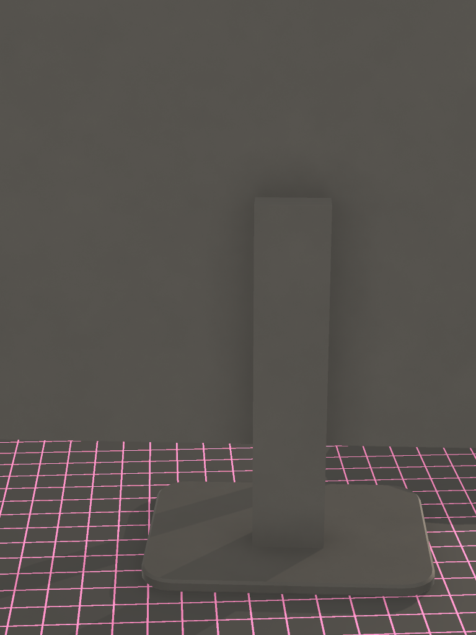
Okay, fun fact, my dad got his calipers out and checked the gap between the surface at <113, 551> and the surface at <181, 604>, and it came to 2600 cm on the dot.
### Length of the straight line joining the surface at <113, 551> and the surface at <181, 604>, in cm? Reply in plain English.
Roughly 9.7 cm. The 2600 cm figure must have the wrong number or unit.

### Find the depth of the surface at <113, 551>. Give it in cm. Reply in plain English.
Maybe 103.1 cm.

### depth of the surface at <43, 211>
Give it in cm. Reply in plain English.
96.8 cm from the camera.

